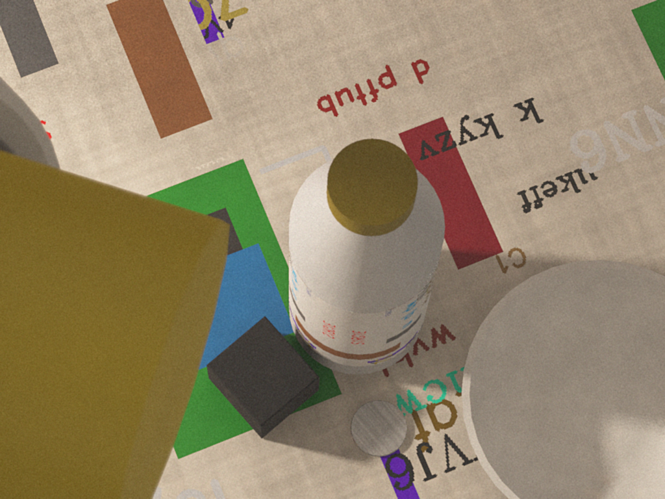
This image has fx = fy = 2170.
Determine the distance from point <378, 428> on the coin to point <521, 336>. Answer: 6.7 centimetres
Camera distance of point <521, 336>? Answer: 86.4 centimetres
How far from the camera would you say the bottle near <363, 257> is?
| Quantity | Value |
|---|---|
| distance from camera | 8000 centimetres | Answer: That 8000 centimetres doesn't fit this picture. I'd estimate 73.9 centimetres.
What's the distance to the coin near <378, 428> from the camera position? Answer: 86.4 centimetres
